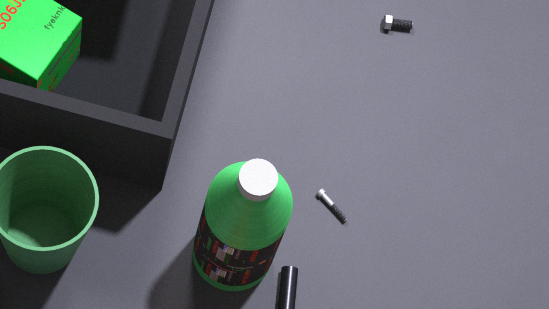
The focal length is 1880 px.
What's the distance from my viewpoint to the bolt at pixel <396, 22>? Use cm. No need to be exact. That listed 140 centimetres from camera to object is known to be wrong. about 169 centimetres
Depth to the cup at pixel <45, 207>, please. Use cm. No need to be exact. about 159 centimetres
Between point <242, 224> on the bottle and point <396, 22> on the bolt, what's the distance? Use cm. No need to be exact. about 32 centimetres
